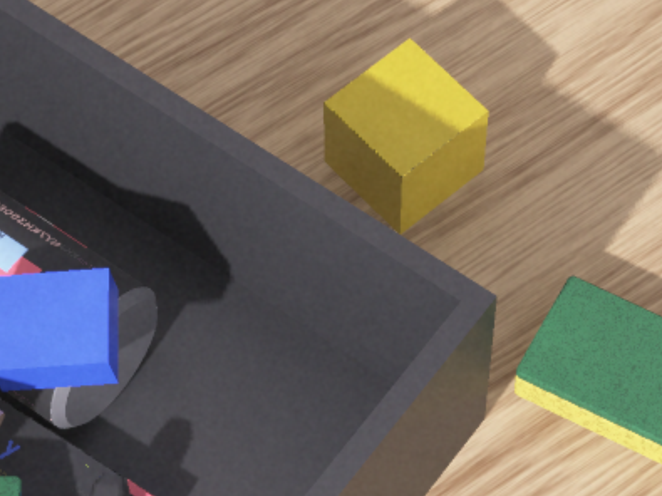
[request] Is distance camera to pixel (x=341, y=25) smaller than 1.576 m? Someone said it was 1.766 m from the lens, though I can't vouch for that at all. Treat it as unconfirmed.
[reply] yep
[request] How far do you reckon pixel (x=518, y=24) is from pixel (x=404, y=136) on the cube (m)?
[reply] 0.127 m
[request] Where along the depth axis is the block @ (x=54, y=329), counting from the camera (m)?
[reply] 1.168 m
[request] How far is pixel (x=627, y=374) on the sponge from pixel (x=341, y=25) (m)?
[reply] 0.244 m
